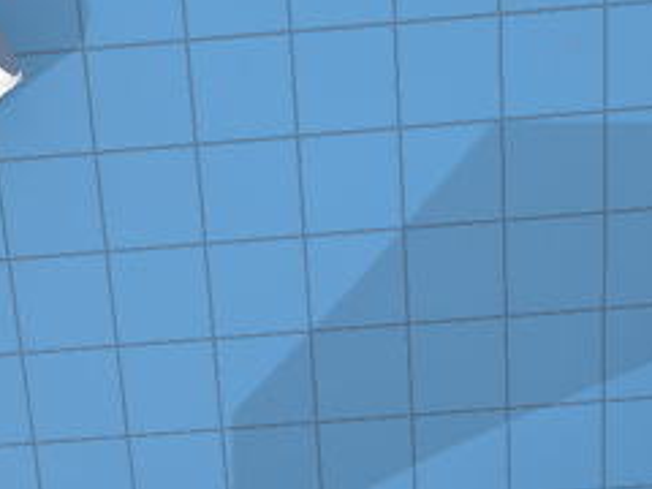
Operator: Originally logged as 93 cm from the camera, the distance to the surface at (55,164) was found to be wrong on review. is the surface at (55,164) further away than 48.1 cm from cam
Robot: nope
